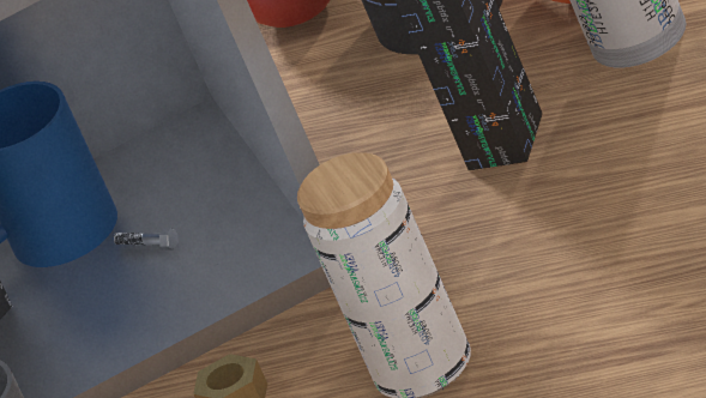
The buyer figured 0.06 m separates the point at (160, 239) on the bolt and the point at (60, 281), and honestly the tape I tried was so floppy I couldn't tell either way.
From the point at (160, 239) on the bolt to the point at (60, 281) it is 0.07 m.
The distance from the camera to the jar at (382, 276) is 4.25 m.
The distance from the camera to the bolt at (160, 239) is 4.49 m.
